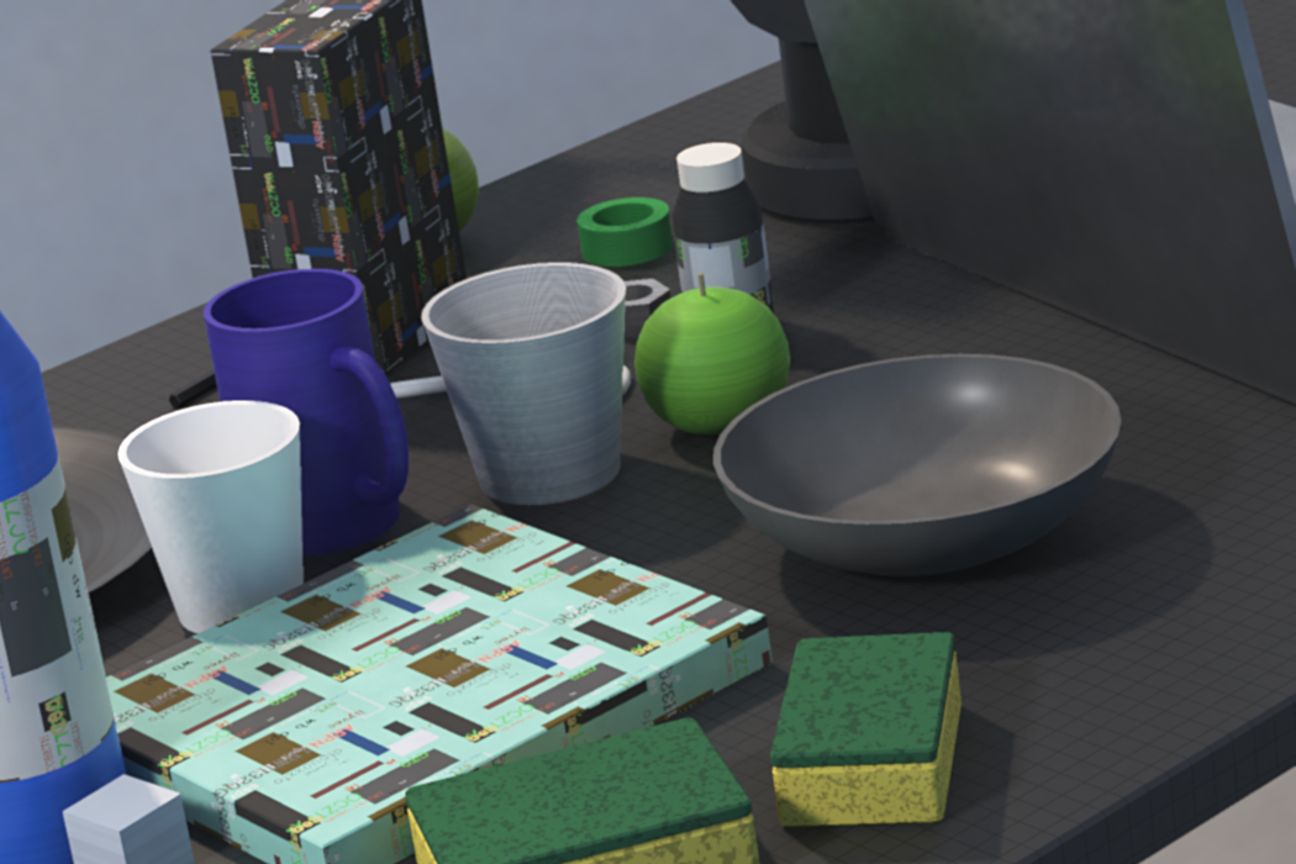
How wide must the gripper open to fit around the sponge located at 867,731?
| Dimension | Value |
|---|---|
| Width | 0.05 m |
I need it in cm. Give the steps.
Real size = 5.0 cm (as stated)
Answer: 5.0 cm
